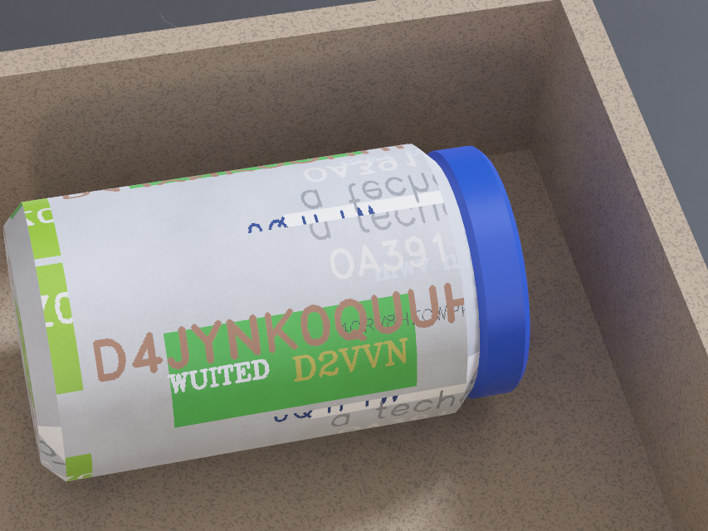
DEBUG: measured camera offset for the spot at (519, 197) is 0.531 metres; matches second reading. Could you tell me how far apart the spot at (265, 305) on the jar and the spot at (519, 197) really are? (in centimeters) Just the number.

11.7

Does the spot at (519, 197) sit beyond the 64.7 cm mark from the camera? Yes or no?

no

